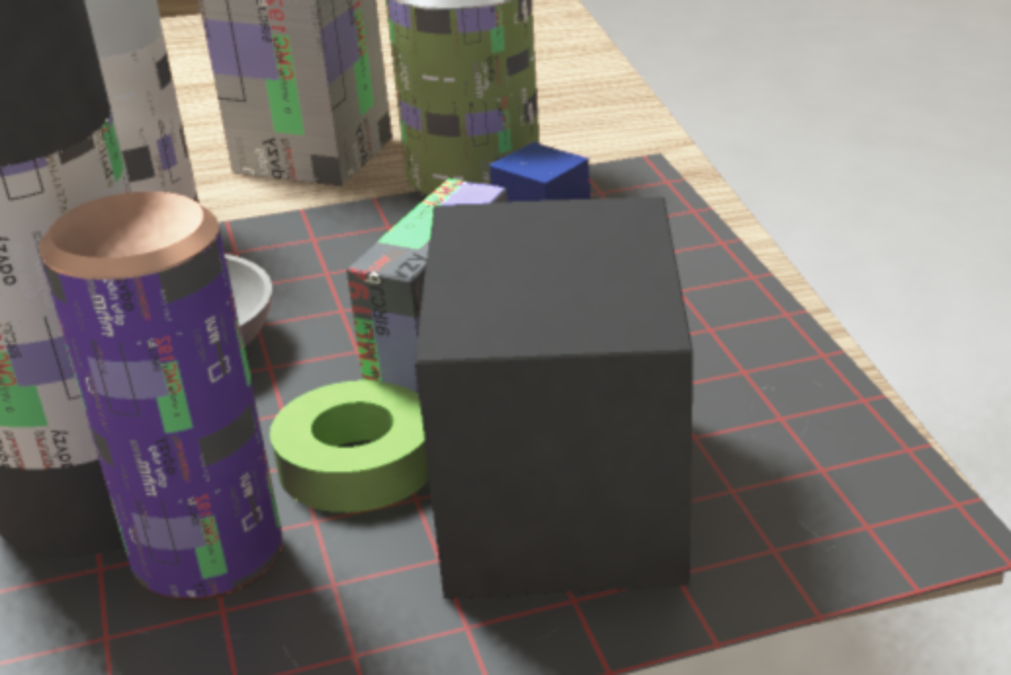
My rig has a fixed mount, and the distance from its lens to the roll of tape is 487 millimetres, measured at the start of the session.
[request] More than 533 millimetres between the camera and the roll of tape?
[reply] no
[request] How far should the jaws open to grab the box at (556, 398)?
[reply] 75 millimetres
